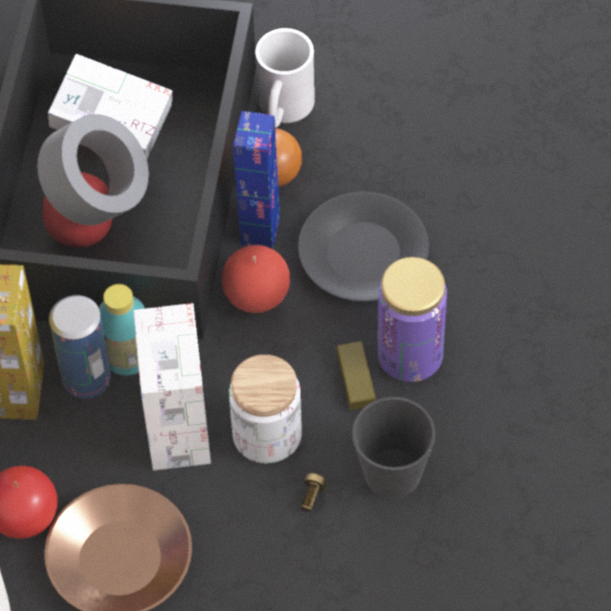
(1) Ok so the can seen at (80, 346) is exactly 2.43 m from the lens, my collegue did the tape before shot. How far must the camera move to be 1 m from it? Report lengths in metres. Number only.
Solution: 1.43
